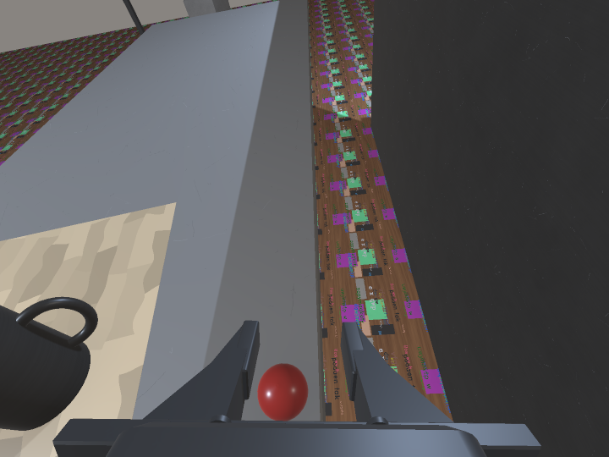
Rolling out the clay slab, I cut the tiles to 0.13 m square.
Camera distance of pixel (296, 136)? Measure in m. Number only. 0.487
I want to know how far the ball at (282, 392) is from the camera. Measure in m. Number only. 0.207
